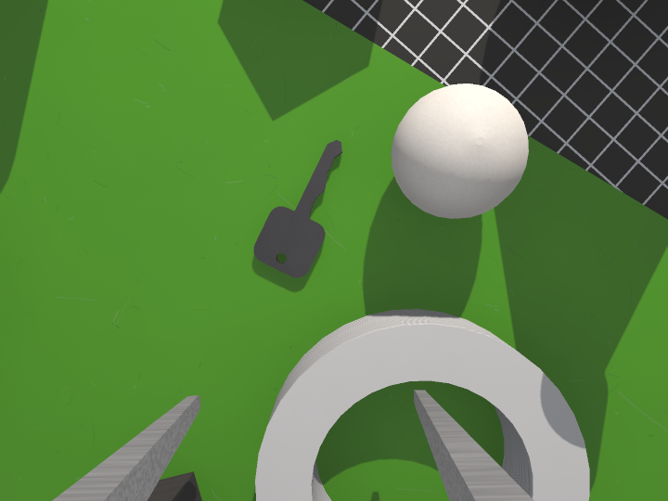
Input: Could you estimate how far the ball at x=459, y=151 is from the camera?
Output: Somewhere near 11.4 cm.
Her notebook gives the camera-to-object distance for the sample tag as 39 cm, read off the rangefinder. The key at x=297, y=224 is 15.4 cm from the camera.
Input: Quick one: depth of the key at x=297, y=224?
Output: The stated value is 15.4 cm.
